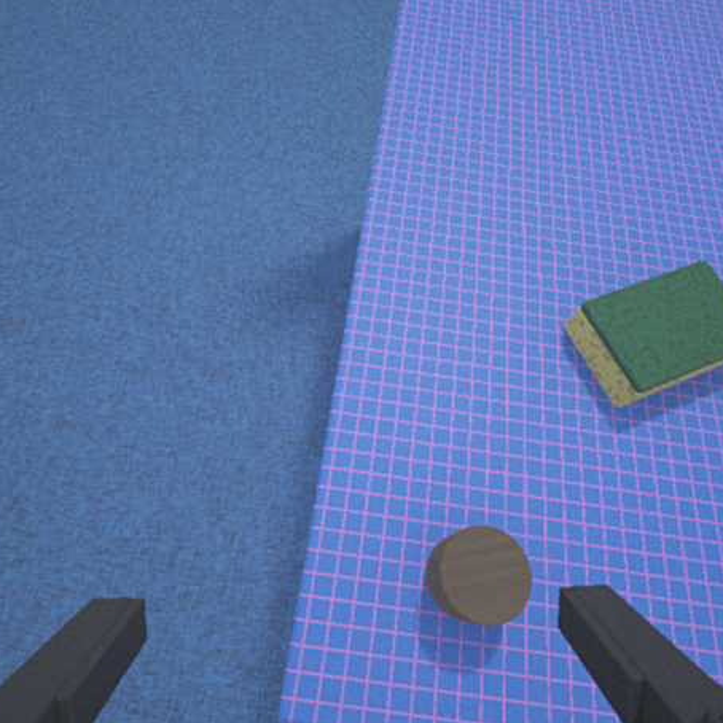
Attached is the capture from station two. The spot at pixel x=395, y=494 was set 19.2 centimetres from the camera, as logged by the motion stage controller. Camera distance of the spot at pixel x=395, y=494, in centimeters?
19.2 centimetres

